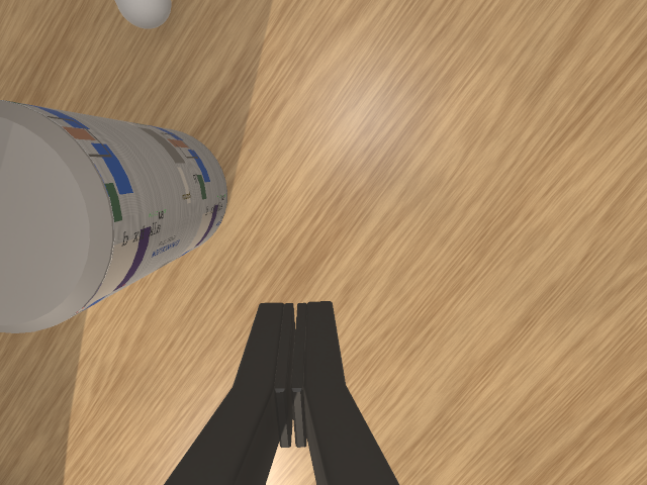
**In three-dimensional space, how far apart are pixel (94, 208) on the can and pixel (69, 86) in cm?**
15.4

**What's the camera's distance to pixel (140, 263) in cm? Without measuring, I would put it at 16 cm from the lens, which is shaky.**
14.7

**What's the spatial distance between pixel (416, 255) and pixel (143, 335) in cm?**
16.2

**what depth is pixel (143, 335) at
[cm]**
25.6

